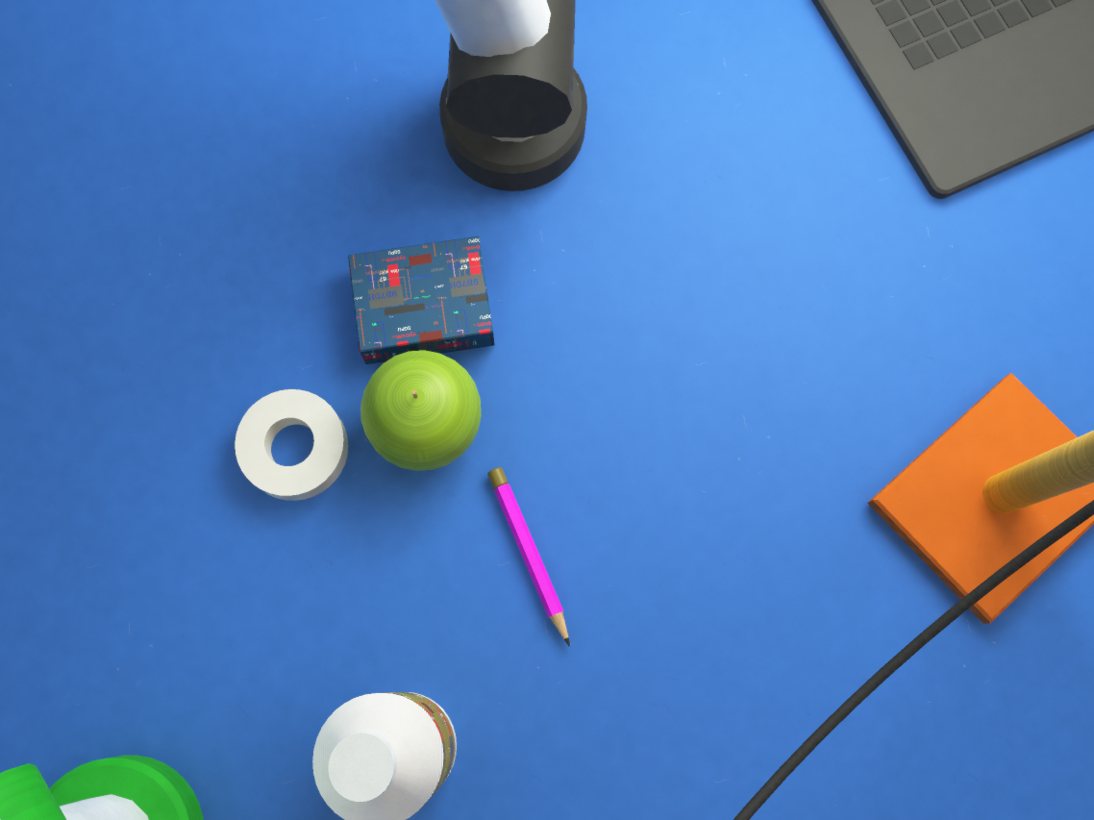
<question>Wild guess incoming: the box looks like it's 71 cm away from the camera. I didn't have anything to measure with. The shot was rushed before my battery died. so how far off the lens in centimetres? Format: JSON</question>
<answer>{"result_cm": 71.5}</answer>
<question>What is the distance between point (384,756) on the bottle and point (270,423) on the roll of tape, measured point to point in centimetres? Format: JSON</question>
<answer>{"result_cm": 27}</answer>
